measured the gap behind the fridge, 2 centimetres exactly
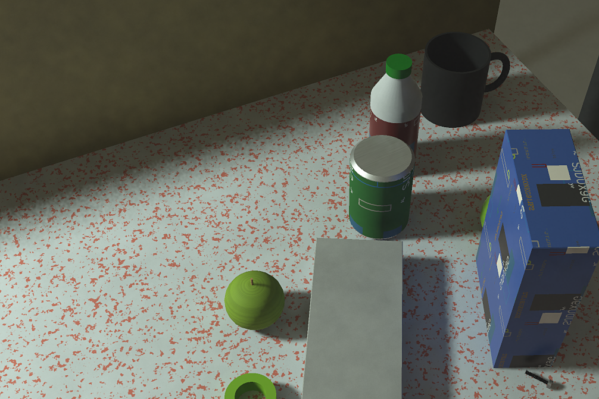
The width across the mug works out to 10 centimetres.
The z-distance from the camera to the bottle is 91 centimetres.
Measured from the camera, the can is 86 centimetres away.
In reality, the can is 7 centimetres wide.
